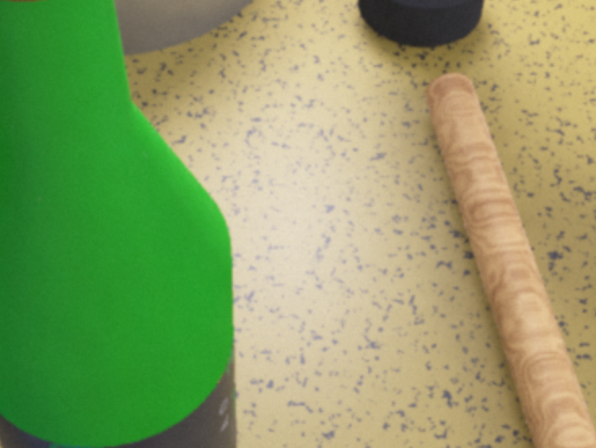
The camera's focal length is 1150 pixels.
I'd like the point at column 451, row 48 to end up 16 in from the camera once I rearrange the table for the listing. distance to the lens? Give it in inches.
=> 24.9
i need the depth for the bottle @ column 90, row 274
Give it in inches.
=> 10.5
